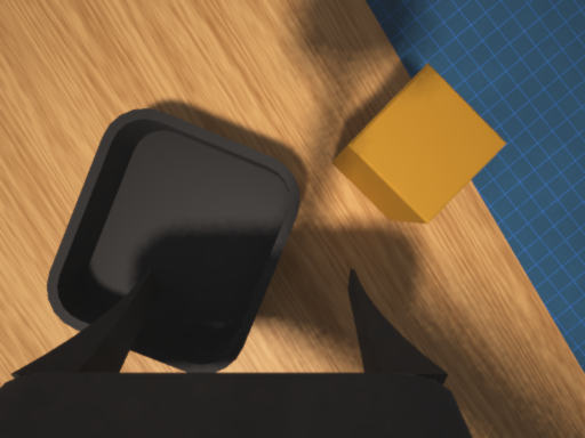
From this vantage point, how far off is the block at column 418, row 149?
About 4.6 in.
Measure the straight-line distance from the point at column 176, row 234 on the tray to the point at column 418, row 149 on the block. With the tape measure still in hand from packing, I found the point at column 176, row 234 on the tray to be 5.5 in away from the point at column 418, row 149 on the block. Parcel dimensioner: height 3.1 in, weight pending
5.5 in.
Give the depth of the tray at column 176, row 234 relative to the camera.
About 6.9 in.
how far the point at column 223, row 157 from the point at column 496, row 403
About 9.1 in.
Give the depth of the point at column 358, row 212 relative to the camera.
About 7.1 in.
